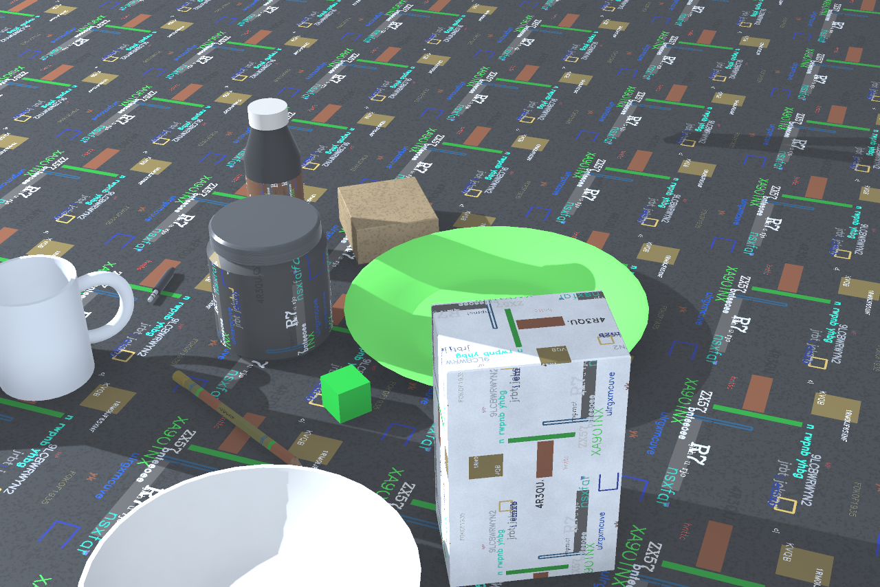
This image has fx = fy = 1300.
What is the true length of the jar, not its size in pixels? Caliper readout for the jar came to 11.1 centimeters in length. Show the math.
Real size = 11.1 cm (as stated)
No estimate is needed, so the answer is 11.1 cm.
